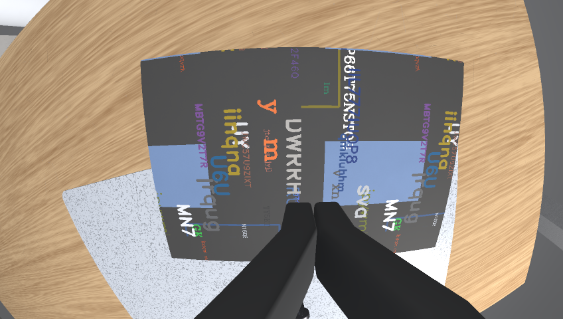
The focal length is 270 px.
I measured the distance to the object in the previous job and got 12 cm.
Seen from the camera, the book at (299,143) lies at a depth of 17 cm.
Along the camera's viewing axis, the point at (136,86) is 17 cm out.
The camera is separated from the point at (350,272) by 7 cm.
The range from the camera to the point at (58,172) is 19 cm.
